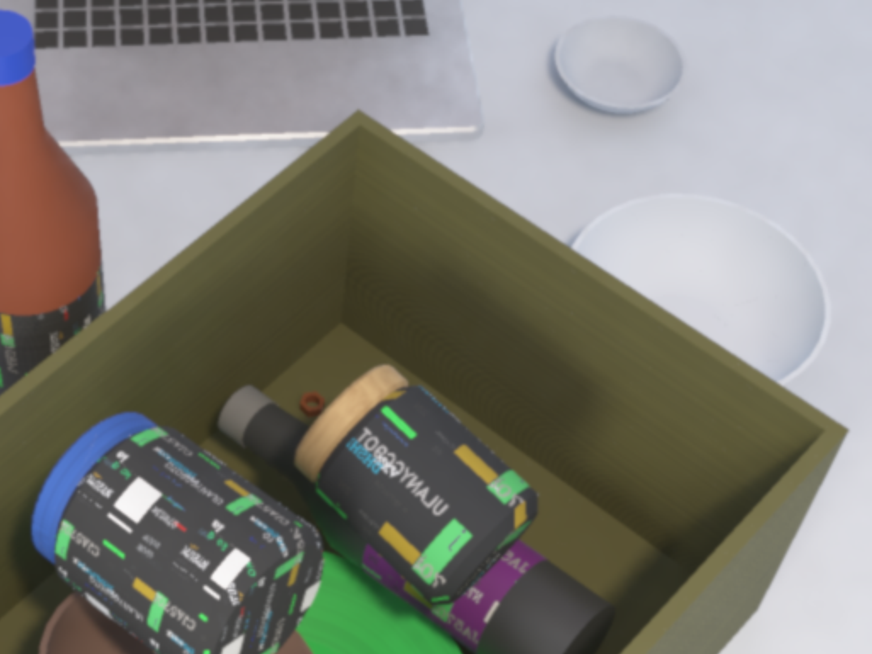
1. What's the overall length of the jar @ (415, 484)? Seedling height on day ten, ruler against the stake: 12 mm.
It's 107 mm long.
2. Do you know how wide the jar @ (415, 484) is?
roughly 70 mm
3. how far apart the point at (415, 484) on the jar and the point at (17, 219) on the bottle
225 mm or so.
